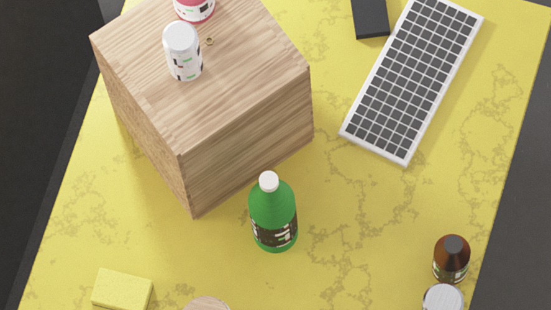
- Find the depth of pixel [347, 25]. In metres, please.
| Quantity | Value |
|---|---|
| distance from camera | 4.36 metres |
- 4.36 metres
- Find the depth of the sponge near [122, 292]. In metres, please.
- About 4.19 metres
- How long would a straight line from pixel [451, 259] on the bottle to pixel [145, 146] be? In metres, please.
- About 0.6 metres
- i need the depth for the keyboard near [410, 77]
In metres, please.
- About 4.31 metres
